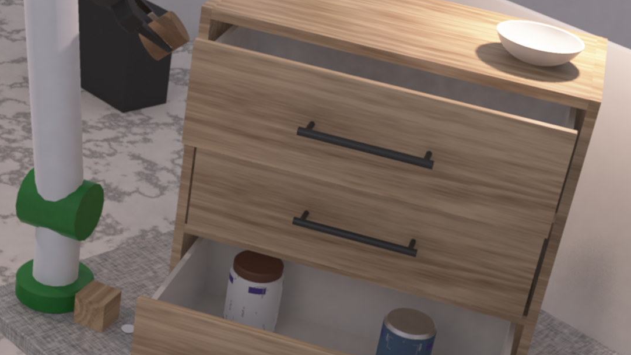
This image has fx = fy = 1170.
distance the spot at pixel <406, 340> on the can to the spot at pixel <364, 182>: 0.8 ft
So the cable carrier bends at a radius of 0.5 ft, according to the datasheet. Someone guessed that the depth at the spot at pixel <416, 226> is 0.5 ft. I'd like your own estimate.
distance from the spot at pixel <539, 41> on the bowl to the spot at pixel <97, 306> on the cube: 2.3 ft
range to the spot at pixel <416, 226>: 5 ft
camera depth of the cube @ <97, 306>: 5.4 ft
